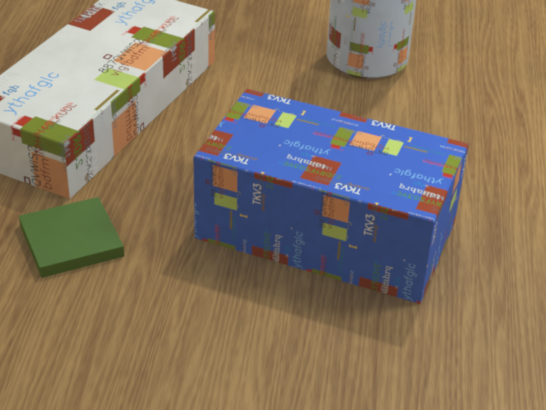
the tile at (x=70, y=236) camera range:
716 mm.
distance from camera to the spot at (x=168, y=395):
625 mm.
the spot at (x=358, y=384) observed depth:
637 mm.
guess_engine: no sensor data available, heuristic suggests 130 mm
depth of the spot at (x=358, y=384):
637 mm.
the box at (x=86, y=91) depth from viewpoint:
779 mm.
